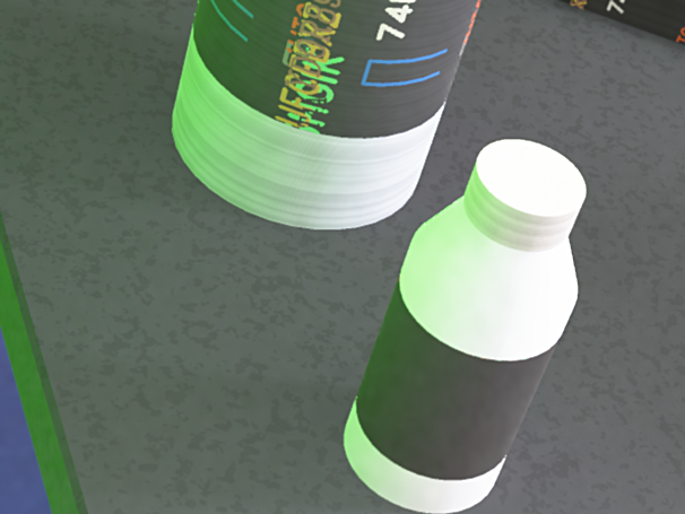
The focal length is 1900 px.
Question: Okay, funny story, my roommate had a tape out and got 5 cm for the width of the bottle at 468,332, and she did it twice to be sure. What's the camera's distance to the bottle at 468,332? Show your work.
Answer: True span = 5.0 cm (from the question)
Endpoints: (393, 291), (548, 359)
Span in the image = sqrt((548 - 393)^2 + (359 - 291)^2) = 169 px
Distance = focal length * true span / span in the image = 1900 * 5.0 / 169 = 56.2 cm
